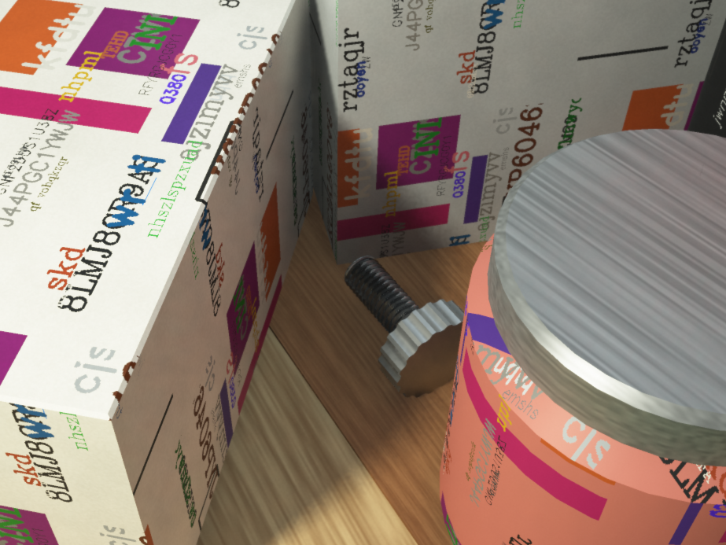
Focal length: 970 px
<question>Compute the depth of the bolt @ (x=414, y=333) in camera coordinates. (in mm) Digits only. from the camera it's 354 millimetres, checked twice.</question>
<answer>354</answer>
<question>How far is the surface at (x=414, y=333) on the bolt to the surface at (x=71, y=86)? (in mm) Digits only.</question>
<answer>145</answer>
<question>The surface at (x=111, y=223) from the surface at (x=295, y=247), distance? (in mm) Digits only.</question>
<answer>164</answer>
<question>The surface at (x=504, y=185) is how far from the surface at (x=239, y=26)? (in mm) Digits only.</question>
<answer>135</answer>
